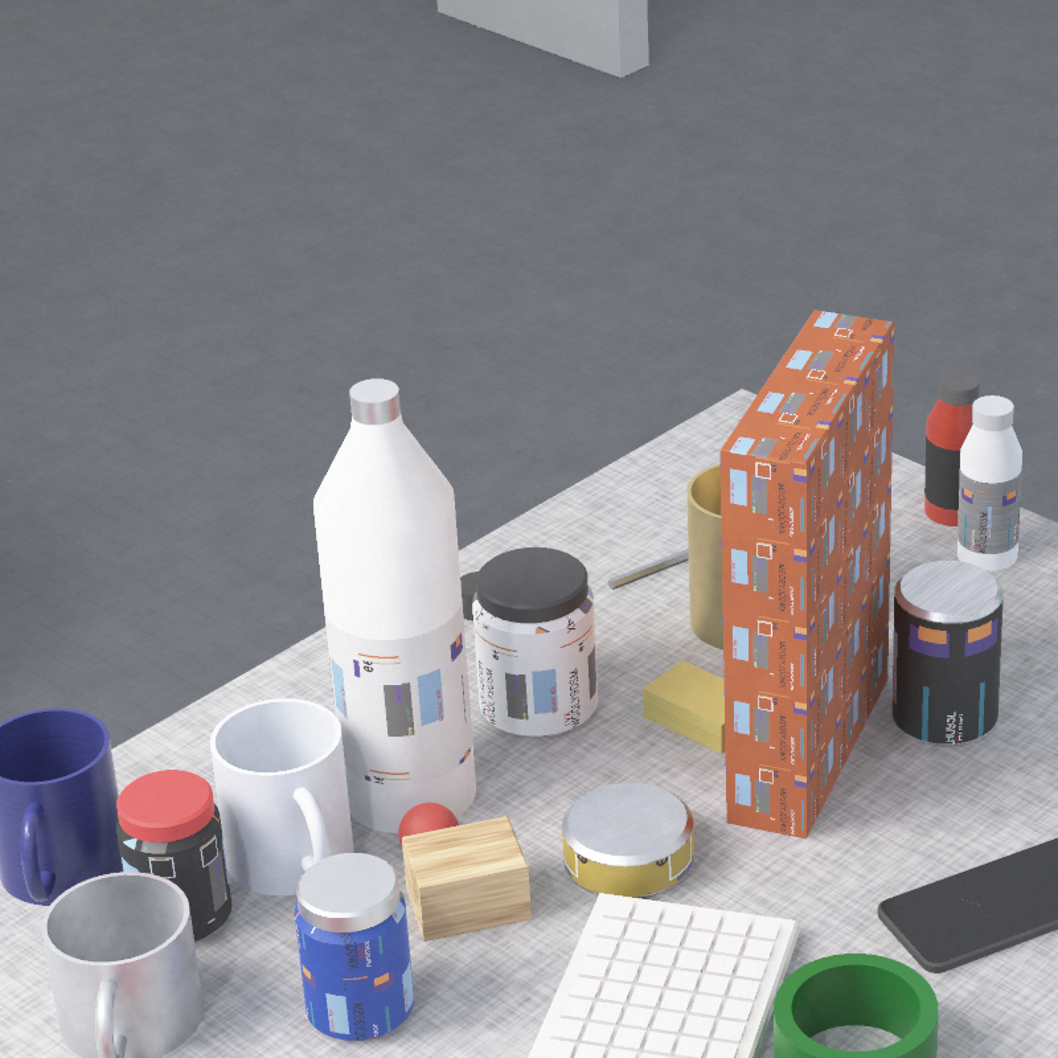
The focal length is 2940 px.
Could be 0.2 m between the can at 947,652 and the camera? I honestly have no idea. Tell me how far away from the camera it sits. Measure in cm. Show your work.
True size ≈ 7.3 cm
Edges: (893, 652), (1000, 654)
Apparent size = sqrt((1000 - 893)^2 + (654 - 652)^2) = 107 px
Depth = focal length * true size / apparent size = 2940 * 7.3 / 107 = 200.6 cm
